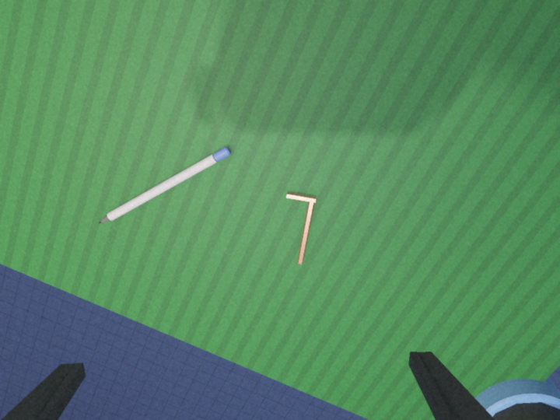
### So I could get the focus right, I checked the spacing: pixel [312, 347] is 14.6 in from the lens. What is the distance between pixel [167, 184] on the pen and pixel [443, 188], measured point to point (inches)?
8.4 in

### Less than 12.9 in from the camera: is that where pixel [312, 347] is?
no

